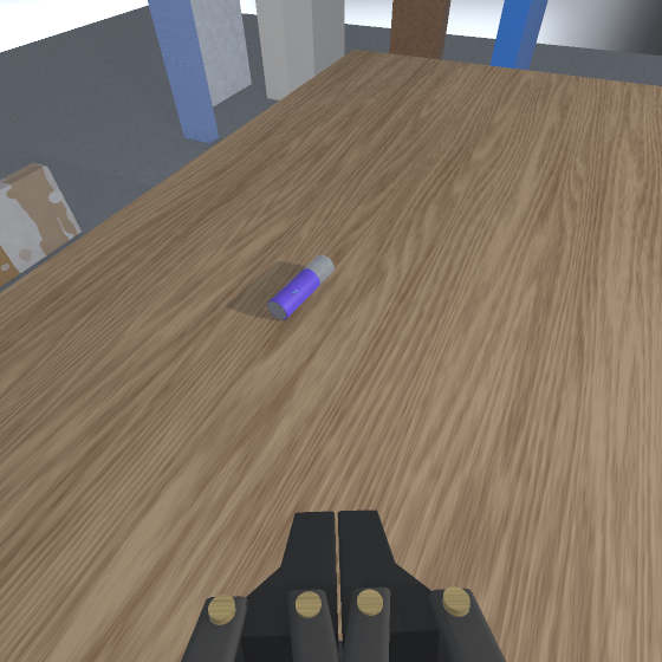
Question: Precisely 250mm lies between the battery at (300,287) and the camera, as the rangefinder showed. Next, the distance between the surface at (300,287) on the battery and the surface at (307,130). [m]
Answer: About 0.242 m.

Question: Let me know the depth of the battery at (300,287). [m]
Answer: 0.25 m.

